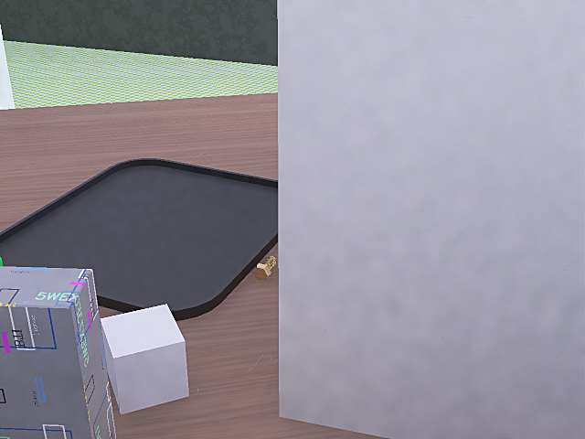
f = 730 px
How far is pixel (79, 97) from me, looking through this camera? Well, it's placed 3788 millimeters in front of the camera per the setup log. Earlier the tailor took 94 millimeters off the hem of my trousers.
3788 millimeters.
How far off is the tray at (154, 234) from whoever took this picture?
906 millimeters.
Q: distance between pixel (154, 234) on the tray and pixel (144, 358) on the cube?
315 millimeters.
